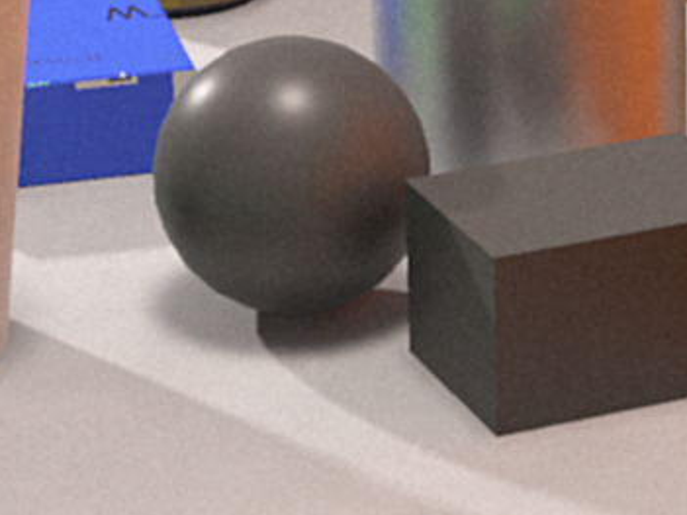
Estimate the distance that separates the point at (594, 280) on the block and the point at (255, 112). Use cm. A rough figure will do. 9 centimeters
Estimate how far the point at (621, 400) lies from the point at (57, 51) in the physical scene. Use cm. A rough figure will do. 22 centimeters
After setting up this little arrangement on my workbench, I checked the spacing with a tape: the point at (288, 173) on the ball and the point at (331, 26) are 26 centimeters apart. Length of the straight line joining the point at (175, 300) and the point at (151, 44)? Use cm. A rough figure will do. 12 centimeters
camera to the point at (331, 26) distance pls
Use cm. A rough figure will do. 114 centimeters
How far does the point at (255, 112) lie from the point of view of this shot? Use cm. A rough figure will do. 89 centimeters
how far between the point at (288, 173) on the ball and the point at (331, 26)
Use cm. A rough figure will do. 26 centimeters
